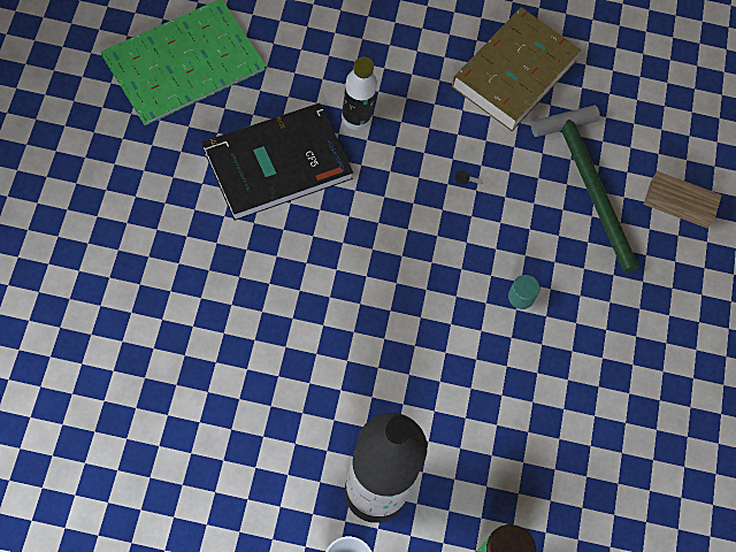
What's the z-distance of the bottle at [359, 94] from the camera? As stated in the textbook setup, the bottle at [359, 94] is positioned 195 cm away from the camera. 195 cm
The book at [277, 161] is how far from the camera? 199 cm
